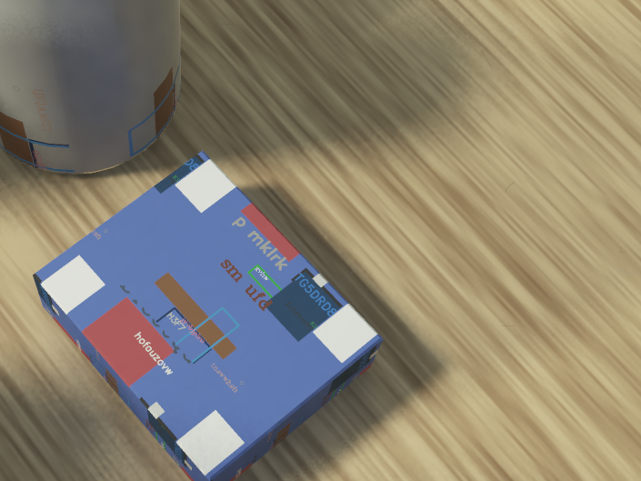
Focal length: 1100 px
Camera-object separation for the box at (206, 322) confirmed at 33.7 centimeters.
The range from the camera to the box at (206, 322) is 33.7 centimeters.
